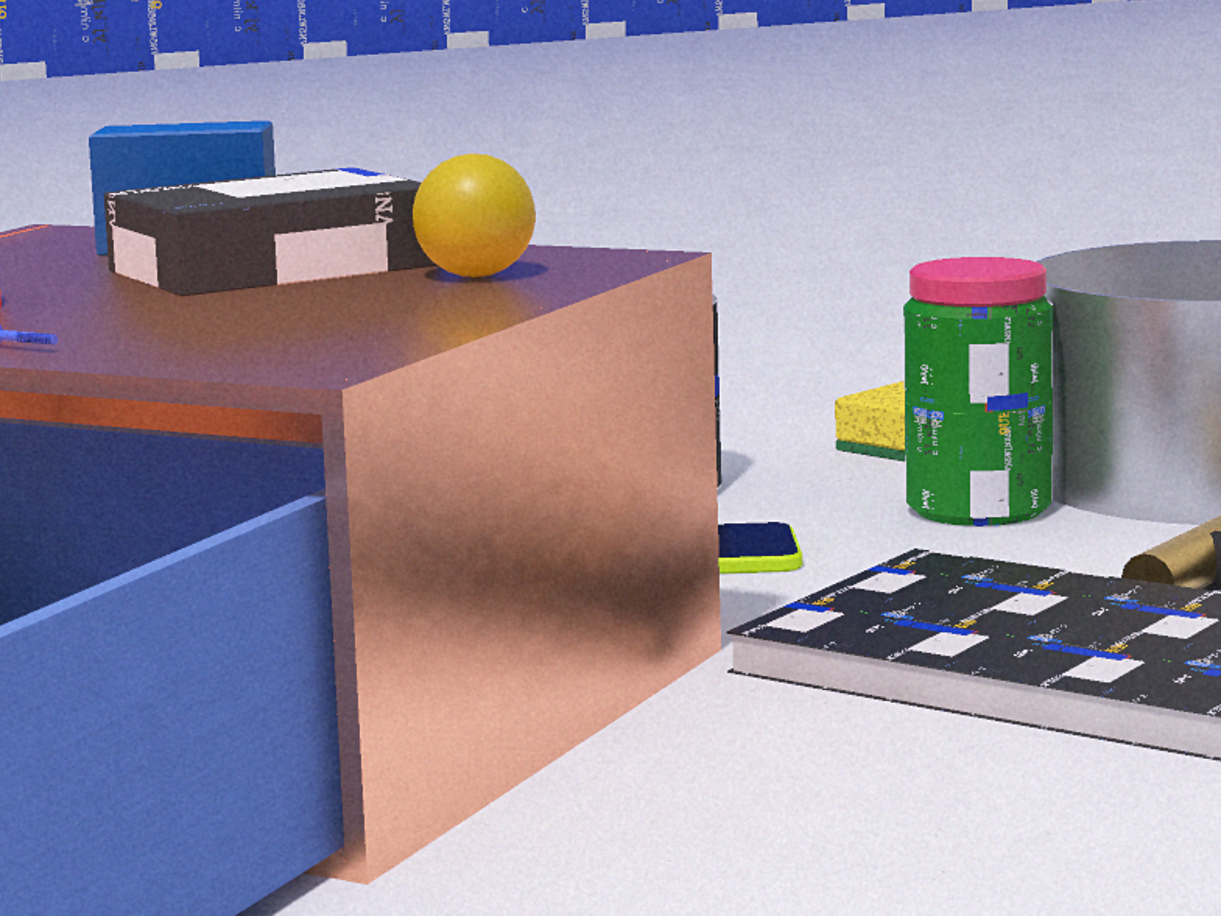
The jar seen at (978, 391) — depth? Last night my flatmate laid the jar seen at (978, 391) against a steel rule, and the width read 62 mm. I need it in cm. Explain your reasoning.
True span ~ 6.2 cm (from the question)
Endpoints: (905, 391), (1052, 391)
Apparent span = 1052 - 905 = 147 px
Focal length ~ 2910 px
Depth = focal length * true span / apparent span = 2910 * 6.2 / 147 = 122.7 cm
